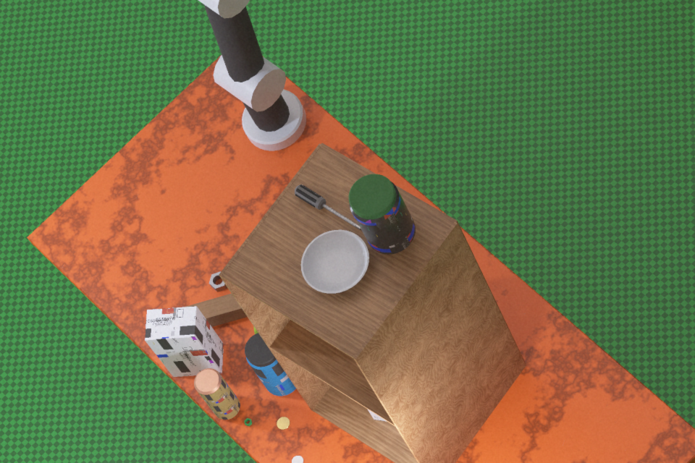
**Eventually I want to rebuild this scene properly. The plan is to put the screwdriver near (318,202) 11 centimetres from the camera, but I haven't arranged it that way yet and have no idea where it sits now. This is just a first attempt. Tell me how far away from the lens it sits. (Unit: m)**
4.56

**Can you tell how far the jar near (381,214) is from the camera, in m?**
4.38

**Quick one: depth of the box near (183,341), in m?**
5.04

